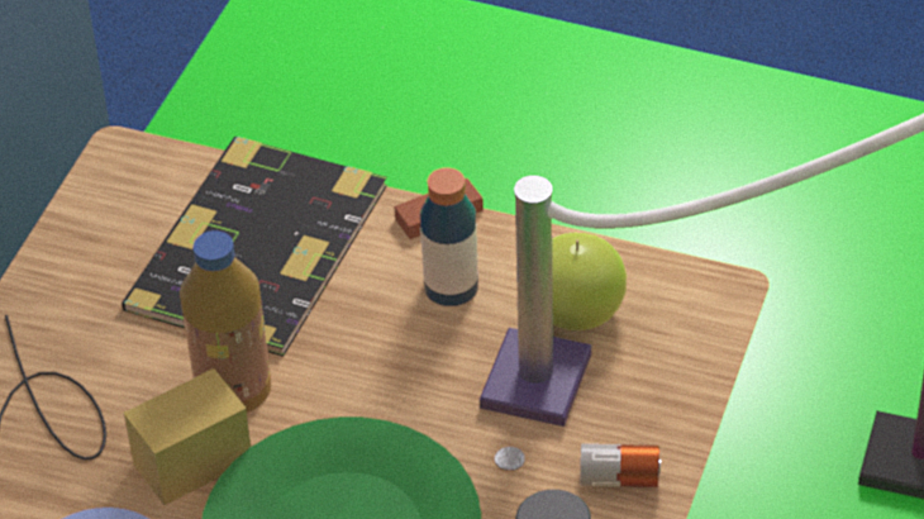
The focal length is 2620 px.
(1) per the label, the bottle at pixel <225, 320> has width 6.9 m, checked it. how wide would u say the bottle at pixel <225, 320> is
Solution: About 0.06 m, going by the photo. Is 6.9 m a typo?
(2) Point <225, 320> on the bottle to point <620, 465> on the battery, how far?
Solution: ~0.32 m
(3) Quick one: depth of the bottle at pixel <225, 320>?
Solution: ~2 m
